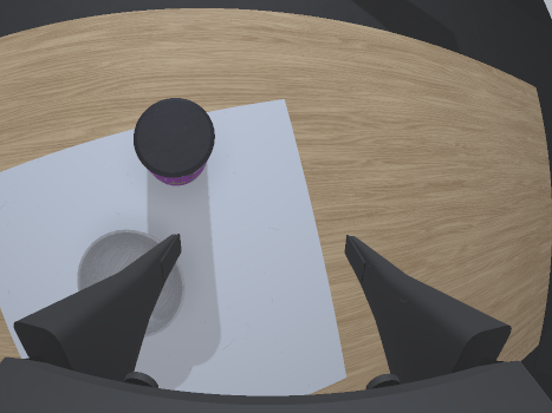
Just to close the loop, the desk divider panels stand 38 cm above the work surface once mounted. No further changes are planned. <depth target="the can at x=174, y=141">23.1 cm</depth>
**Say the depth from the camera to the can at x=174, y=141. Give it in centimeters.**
23.1 cm

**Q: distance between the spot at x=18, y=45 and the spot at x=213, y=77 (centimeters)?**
29 cm

